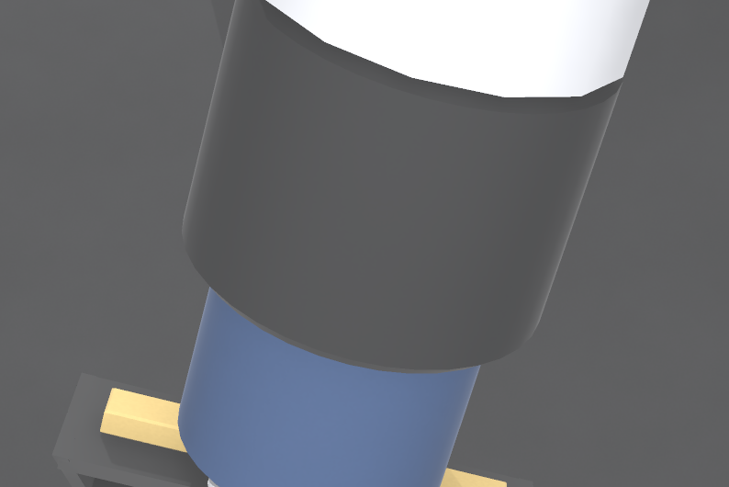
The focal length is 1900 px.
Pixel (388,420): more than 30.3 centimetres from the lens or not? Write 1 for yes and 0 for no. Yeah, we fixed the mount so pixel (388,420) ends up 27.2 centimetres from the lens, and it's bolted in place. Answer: 0
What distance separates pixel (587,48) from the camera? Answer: 24.2 centimetres from the camera.
